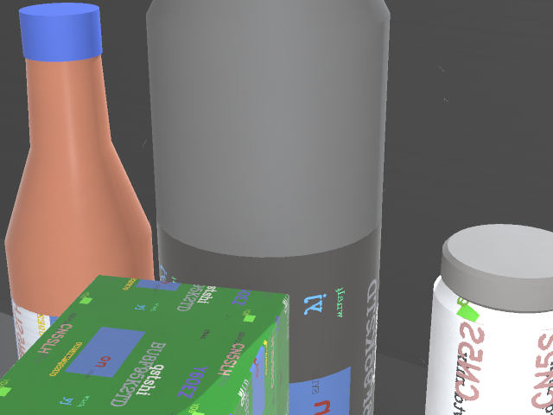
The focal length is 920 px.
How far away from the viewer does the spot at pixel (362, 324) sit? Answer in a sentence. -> The z-distance from the camera to the spot at pixel (362, 324) is 0.353m.
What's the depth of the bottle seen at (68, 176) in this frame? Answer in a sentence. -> The distance between the lens and the bottle seen at (68, 176) is 0.357m.
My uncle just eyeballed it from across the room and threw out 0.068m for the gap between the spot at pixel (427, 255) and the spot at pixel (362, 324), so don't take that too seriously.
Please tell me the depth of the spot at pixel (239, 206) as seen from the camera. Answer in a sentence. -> The camera sees the spot at pixel (239, 206) at a depth of 0.317m.
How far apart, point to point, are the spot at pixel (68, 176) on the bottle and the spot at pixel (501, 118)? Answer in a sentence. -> The direct distance between the spot at pixel (68, 176) on the bottle and the spot at pixel (501, 118) works out to 0.447m.
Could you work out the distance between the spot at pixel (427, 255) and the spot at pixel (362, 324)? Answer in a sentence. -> Taking depth into account, the spot at pixel (427, 255) and the spot at pixel (362, 324) are 0.451m apart.
